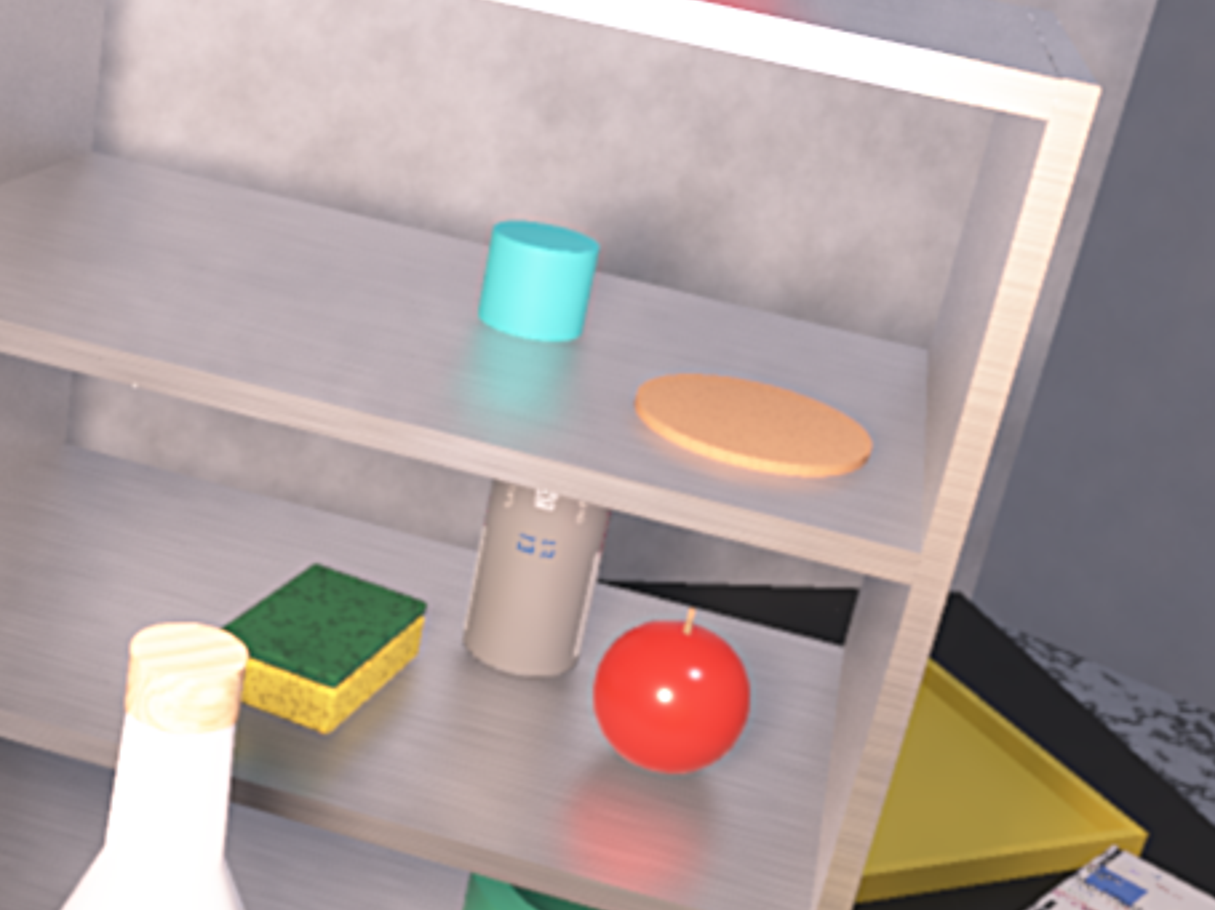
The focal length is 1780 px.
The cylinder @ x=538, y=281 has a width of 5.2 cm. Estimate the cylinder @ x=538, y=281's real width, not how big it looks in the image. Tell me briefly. The physical width of the cylinder @ x=538, y=281 comes out to 5.2 cm.
